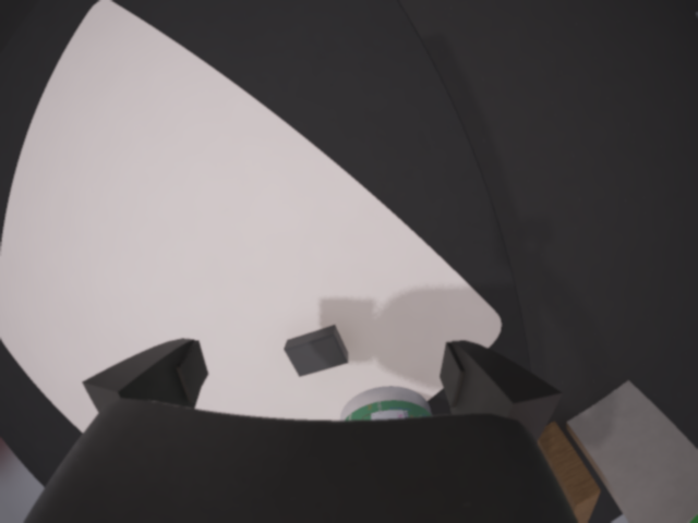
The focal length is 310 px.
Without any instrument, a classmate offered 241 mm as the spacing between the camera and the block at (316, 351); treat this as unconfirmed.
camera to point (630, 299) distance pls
928 mm
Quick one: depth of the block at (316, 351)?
174 mm
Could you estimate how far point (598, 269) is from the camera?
894 mm
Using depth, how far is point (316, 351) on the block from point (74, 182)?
215 mm
